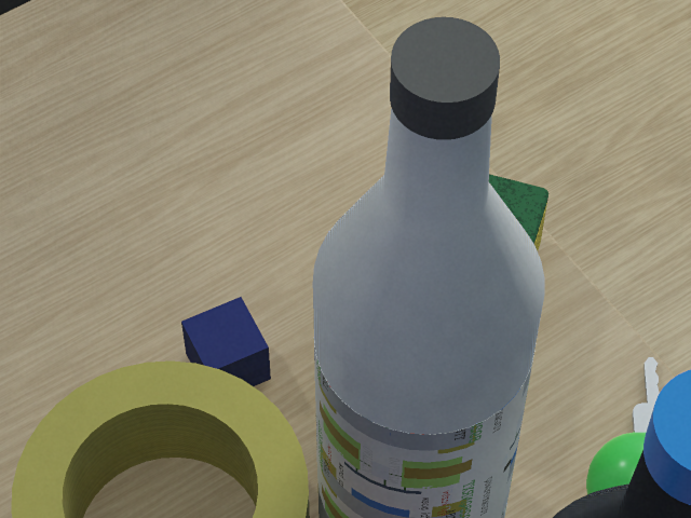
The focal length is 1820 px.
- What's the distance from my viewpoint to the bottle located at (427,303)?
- 55.9 cm
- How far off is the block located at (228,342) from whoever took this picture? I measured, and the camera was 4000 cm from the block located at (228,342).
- About 76.6 cm, going by the photo. Is 4000 cm a typo?
